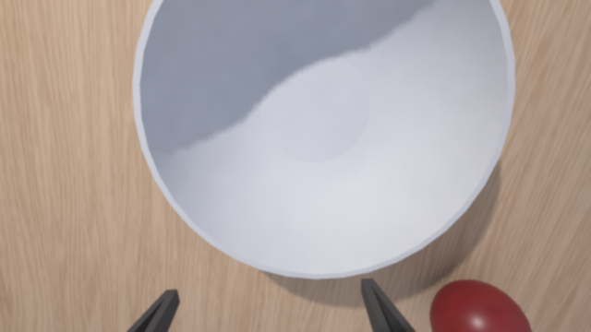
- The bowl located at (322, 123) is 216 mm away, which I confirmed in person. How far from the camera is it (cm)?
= 21.6
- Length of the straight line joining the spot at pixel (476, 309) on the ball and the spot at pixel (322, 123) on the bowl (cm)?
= 18.3
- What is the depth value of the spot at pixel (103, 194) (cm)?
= 23.9
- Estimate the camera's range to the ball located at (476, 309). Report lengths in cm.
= 21.2
